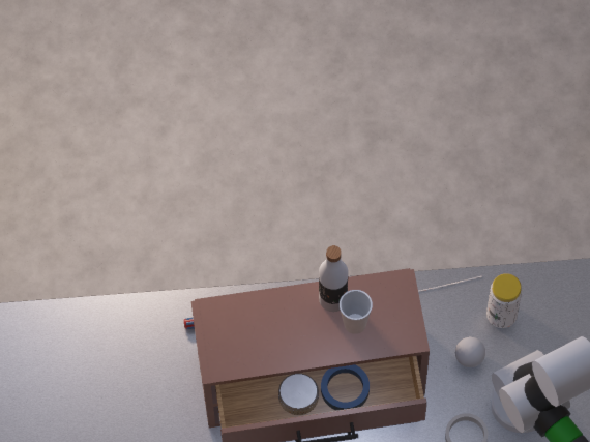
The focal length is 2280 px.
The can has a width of 8 centimeters.
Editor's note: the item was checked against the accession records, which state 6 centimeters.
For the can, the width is 6 centimeters.
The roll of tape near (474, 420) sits 358 centimeters from the camera.
